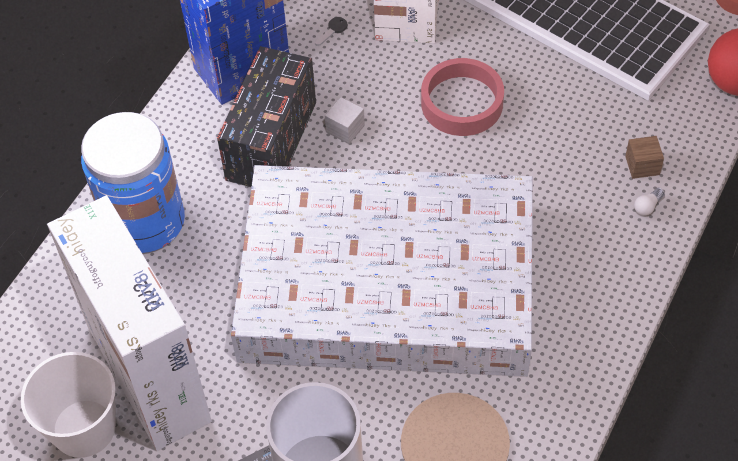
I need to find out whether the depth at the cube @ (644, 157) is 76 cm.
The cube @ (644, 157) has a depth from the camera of 149 cm.
